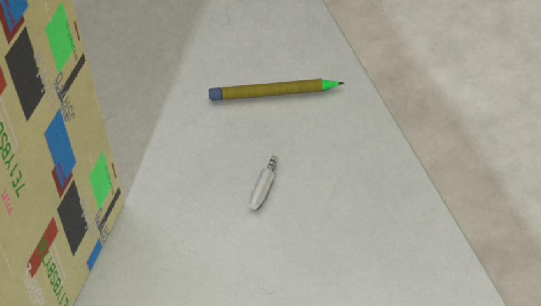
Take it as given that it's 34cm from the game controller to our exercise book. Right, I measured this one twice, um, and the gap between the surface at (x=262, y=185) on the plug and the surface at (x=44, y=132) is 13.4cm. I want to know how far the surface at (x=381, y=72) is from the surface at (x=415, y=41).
7.4cm
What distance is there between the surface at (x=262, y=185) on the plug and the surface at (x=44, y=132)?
13.4cm
